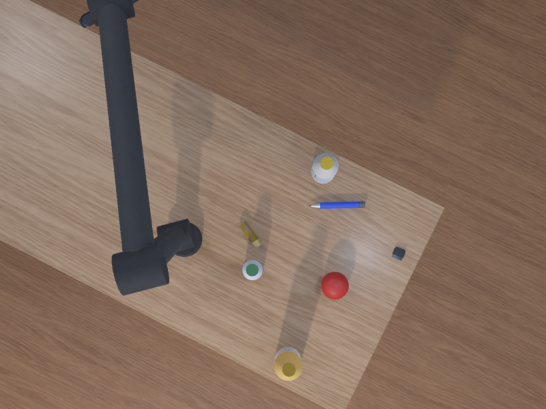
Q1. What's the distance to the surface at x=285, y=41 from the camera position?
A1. 277 cm

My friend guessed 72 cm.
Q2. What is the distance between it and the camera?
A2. 277 cm

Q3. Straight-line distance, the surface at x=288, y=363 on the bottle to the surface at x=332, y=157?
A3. 49 cm

